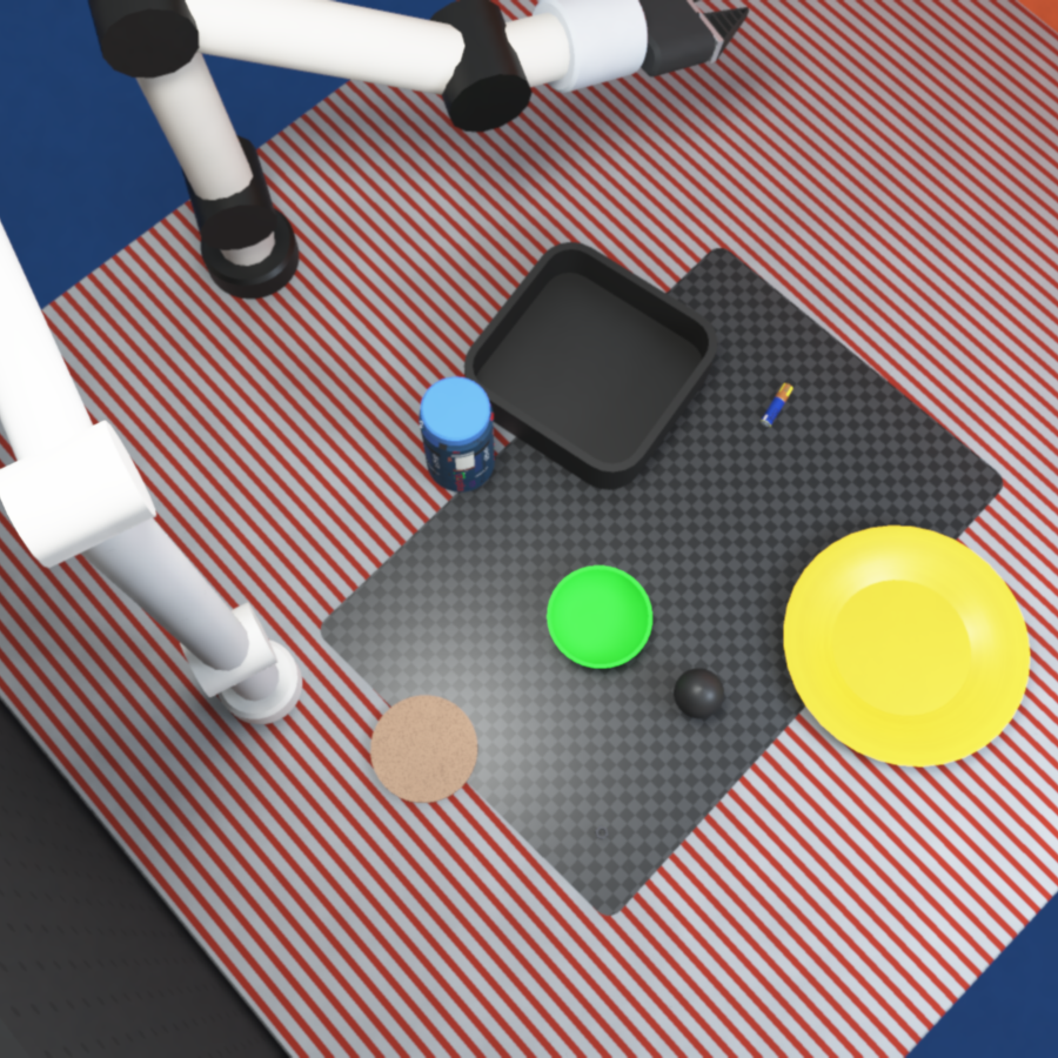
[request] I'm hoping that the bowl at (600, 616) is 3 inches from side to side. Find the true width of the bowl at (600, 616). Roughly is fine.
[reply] 4 inches
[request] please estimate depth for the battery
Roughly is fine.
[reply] 47 inches
